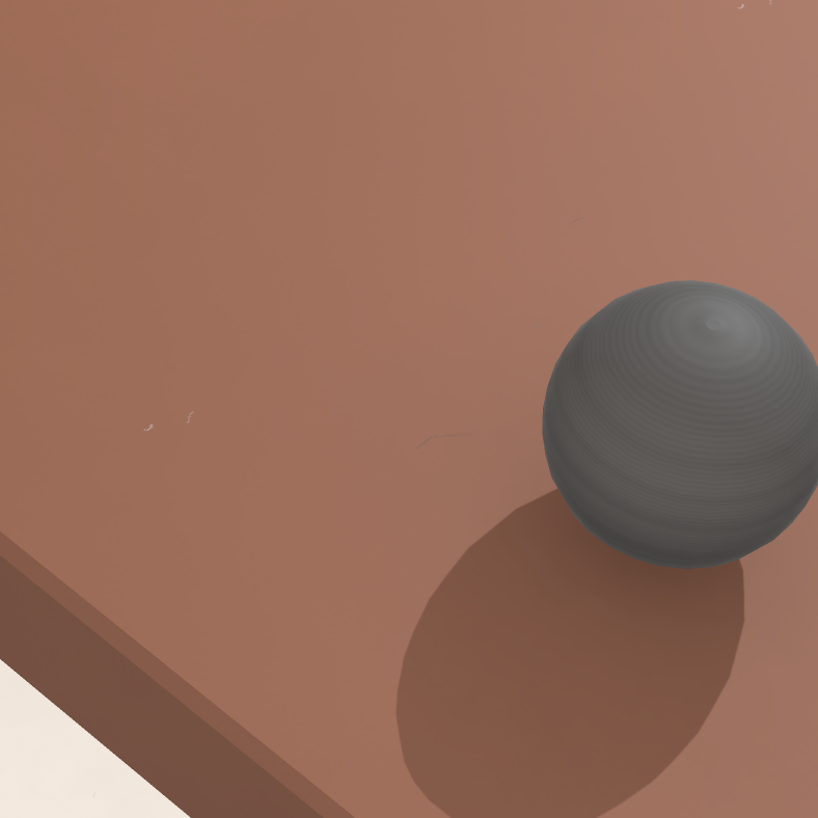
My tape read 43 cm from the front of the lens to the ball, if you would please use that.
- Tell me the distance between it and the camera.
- 43 cm
